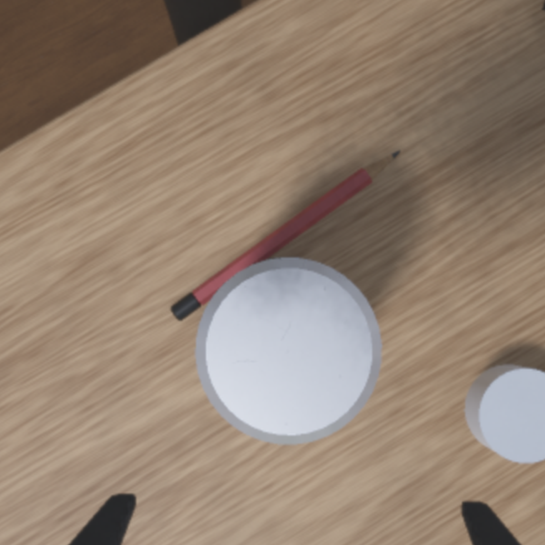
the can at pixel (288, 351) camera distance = 0.252 m
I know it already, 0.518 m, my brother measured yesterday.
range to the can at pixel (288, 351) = 0.518 m
